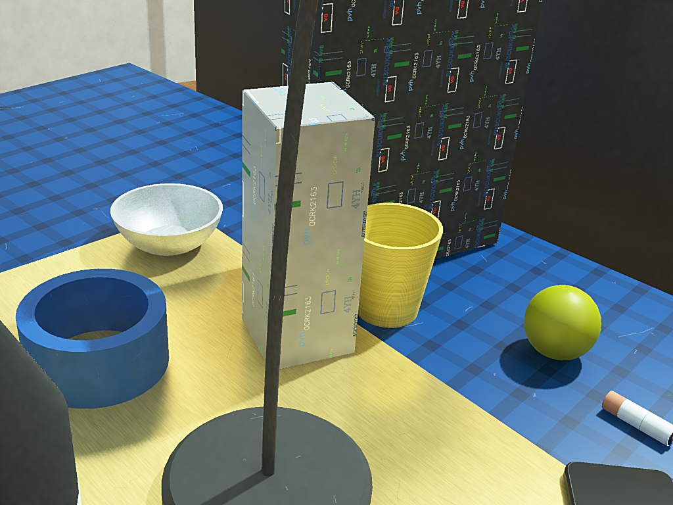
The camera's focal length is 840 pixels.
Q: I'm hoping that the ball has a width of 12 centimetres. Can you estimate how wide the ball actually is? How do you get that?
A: Distance from the camera ≈ 62.1 cm
Opposite edges: (524, 322), (601, 322)
Size in pixels = 601 - 524 = 77 px
Actual size = distance from the camera · size in pixels / focal length = 62.1 · 77 / 840 = 5.7 cm
